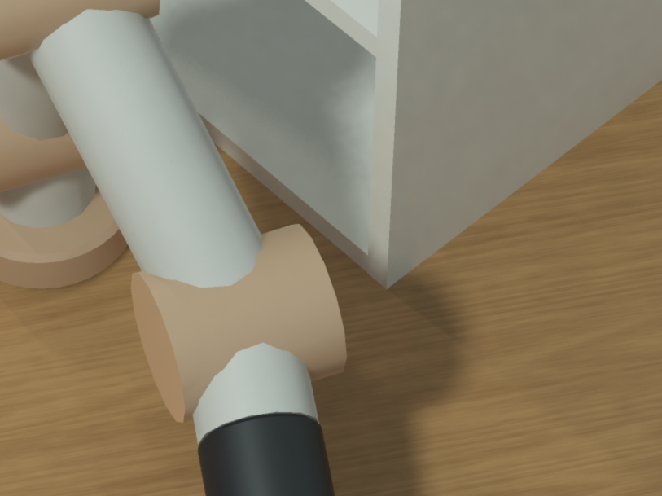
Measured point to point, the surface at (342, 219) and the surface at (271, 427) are 1 foot apart.
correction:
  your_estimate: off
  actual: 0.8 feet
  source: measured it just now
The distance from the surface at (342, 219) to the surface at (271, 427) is 0.8 feet.
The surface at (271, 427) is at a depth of 4.7 feet.
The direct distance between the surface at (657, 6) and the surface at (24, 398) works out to 1.3 feet.
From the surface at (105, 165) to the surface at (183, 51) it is 0.9 feet.
